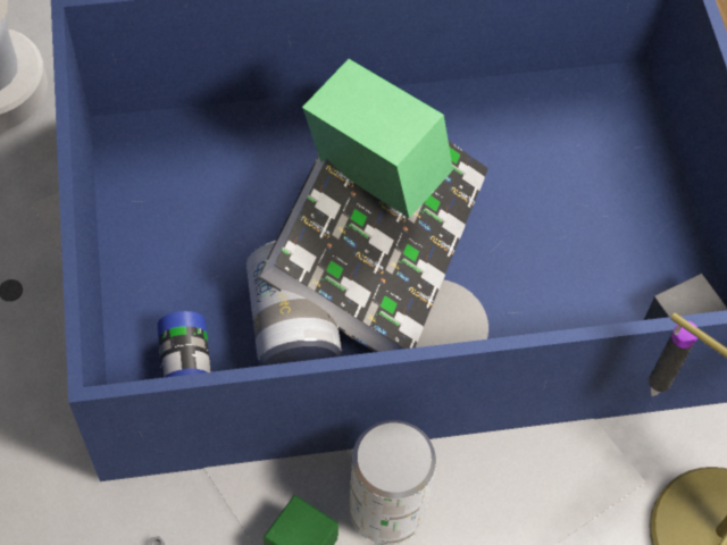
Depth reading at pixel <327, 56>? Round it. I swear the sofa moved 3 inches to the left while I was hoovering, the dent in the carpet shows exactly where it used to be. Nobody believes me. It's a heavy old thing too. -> 52 inches or so.
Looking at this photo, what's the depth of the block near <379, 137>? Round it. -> 44 inches, roughly.
